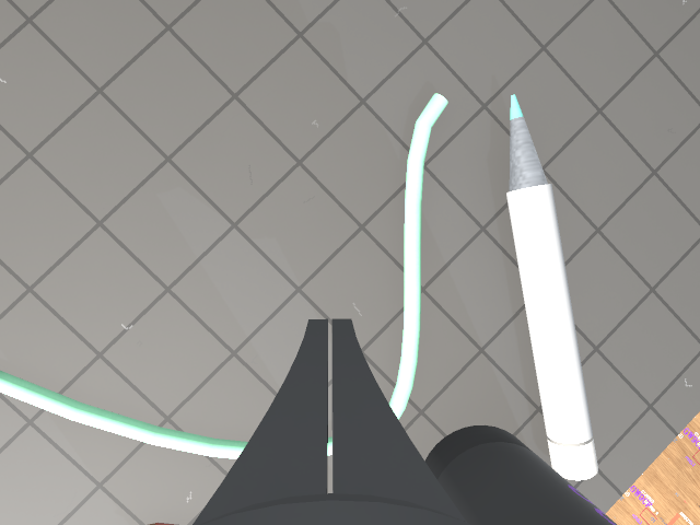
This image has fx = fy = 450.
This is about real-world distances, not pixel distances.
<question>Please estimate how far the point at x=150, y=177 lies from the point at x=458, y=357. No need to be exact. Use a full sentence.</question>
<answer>As the crow flies, the point at x=150, y=177 to the point at x=458, y=357 is 5 inches.</answer>
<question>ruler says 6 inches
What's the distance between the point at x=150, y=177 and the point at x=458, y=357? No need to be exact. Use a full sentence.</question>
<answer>The Euclidean distance from the point at x=150, y=177 to the point at x=458, y=357 measures 6 inches.</answer>
